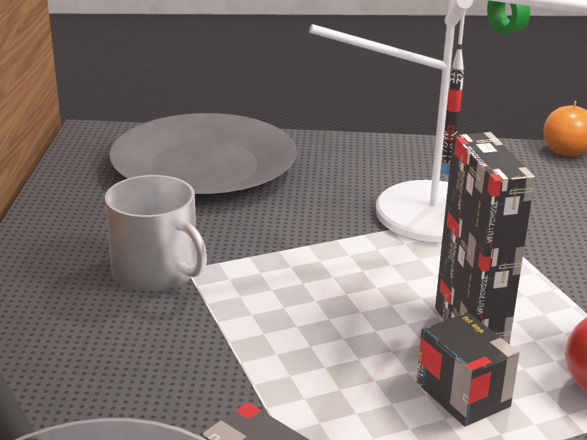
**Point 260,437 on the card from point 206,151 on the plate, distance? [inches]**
21 in

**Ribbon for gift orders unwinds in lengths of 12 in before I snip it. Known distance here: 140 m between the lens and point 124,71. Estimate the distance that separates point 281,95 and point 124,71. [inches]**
23.7 in

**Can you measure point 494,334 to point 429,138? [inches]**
20.9 in

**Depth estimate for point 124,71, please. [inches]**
That 140 m doesn't fit this picture. I'd estimate 142.8 in.

